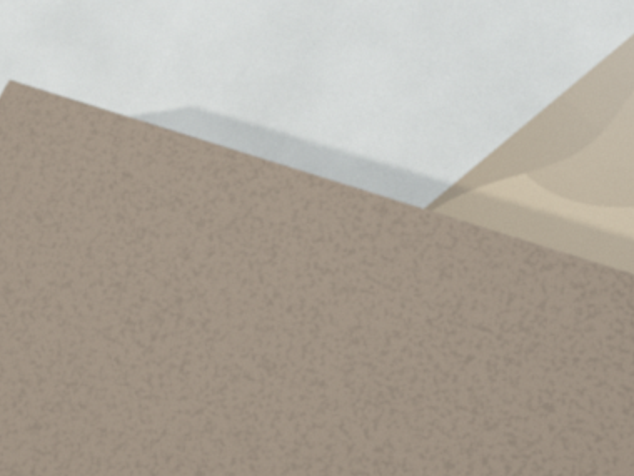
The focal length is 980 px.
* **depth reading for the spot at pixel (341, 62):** 28.1 cm
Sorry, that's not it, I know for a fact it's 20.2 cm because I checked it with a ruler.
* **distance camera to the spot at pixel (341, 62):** 20.2 cm
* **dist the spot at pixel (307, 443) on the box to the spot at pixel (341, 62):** 8.5 cm
